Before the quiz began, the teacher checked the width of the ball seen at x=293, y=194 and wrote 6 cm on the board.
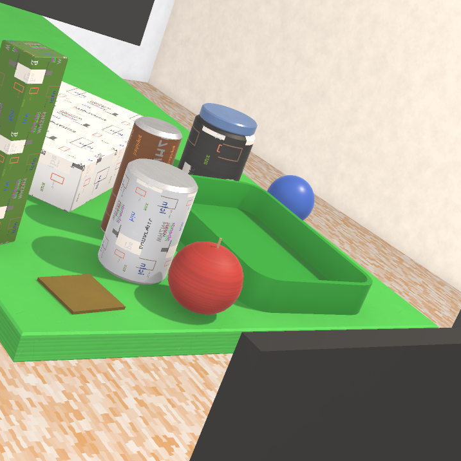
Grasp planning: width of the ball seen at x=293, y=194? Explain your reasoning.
Physical size ≈ 6.0 cm (from the question)
There's nothing to calculate: the width is 6.0 cm.
